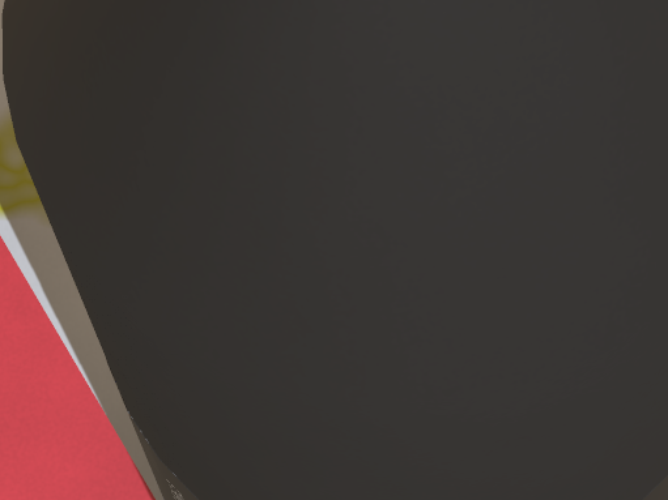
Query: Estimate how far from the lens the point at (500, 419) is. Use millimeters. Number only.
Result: 322
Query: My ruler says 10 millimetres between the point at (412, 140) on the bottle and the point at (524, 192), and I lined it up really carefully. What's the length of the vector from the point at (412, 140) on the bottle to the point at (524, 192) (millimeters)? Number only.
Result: 10
